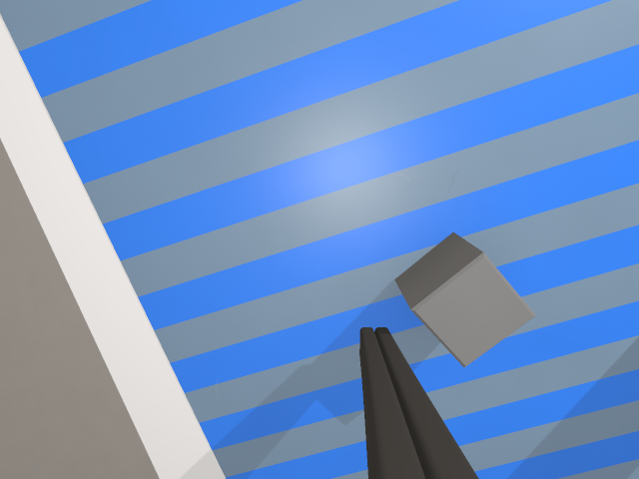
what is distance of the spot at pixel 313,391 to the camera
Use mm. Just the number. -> 208
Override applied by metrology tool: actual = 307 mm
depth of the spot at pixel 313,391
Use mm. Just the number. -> 307
